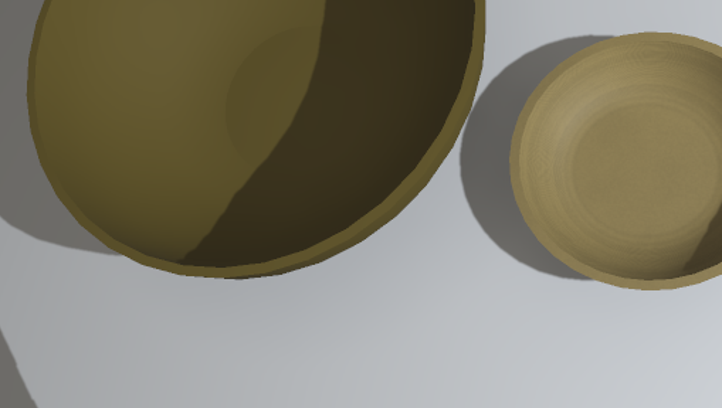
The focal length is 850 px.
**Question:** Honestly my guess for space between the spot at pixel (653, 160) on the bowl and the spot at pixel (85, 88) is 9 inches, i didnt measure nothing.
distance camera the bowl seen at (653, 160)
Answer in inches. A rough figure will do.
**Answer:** Maybe 11 inches.

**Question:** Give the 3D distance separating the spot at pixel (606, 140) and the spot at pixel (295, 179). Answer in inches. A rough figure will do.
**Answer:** I'd say 4 inches.

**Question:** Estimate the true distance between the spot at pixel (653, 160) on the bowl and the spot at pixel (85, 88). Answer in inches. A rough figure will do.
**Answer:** Somewhere around 8 inches.

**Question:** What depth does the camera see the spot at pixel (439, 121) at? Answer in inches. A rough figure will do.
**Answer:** Roughly 11 inches.

